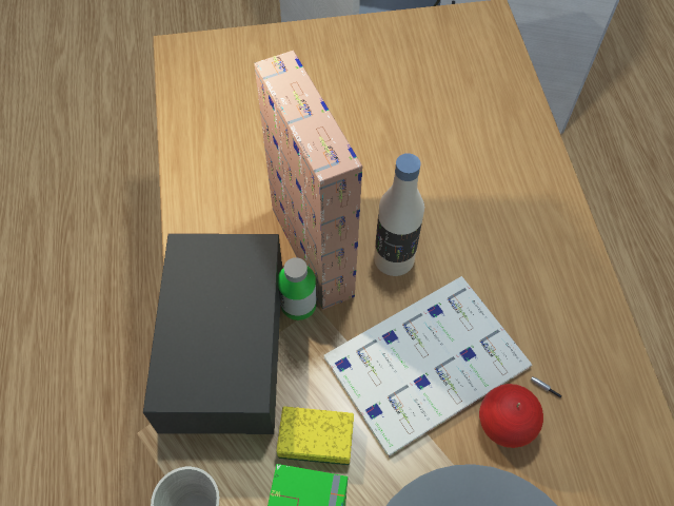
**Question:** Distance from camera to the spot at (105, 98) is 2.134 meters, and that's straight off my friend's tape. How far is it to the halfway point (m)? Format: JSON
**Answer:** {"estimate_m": 1.067}

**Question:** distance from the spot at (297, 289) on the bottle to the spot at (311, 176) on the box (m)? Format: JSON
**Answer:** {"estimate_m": 0.219}

